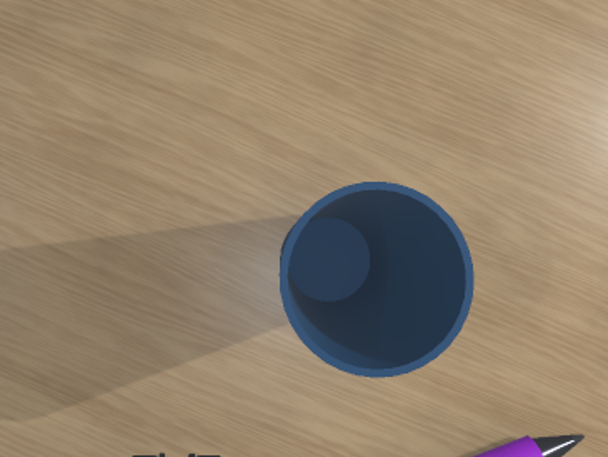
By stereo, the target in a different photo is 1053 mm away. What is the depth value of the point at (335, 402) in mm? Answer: Depth: 346 mm.
